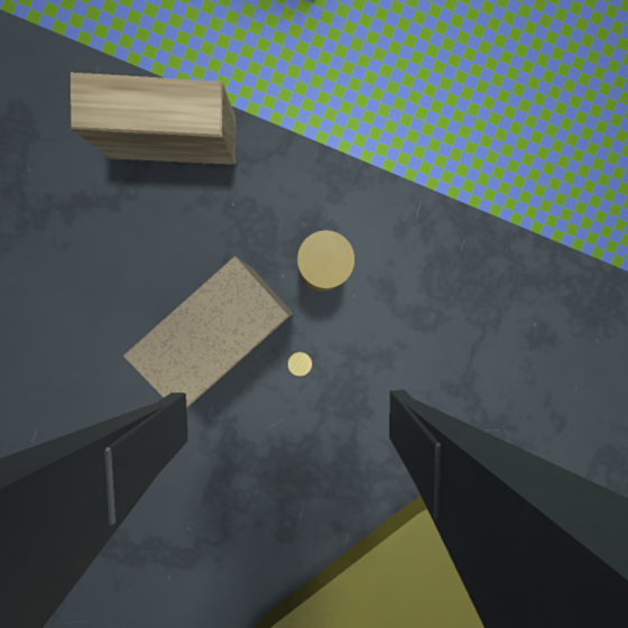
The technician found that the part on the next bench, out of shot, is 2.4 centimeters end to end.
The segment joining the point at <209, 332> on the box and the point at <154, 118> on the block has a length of 14 centimeters.
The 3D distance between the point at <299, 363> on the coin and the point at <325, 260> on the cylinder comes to 9 centimeters.
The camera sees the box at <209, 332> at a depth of 14 centimeters.
